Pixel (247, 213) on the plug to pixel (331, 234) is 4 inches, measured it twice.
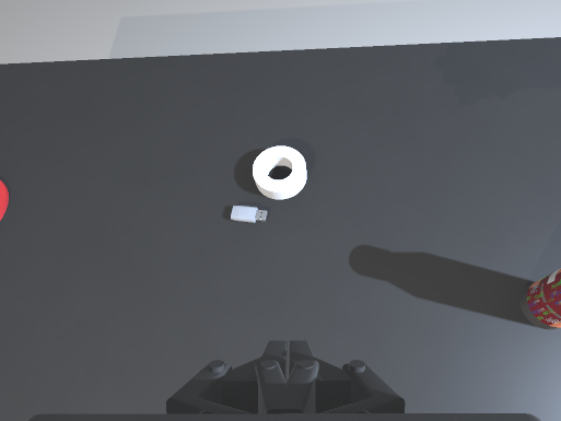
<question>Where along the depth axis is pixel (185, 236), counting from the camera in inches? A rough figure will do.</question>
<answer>18 inches from the camera.</answer>
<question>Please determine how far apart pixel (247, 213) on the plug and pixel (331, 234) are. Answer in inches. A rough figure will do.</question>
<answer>According to the information above, 4 inches.</answer>
